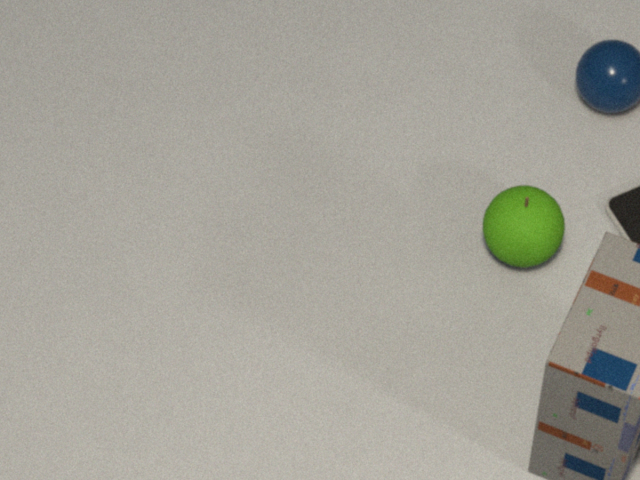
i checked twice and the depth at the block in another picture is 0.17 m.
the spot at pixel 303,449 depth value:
1.317 m.
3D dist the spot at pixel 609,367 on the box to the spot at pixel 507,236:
0.215 m.
